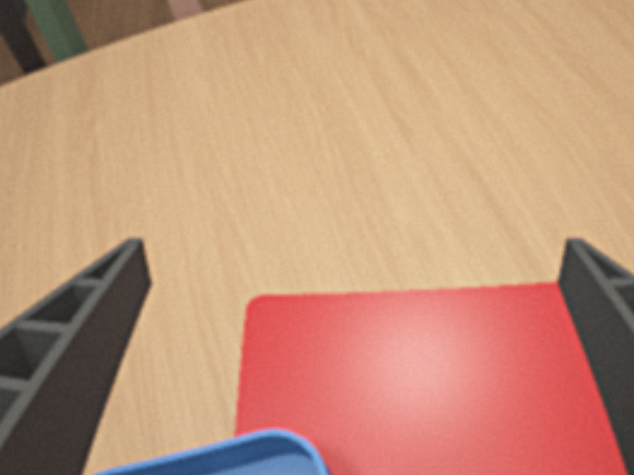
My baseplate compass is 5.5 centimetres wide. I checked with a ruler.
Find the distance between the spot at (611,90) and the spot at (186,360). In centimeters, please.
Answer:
approx 40.4 centimetres
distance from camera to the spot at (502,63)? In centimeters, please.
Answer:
47.8 centimetres, roughly.
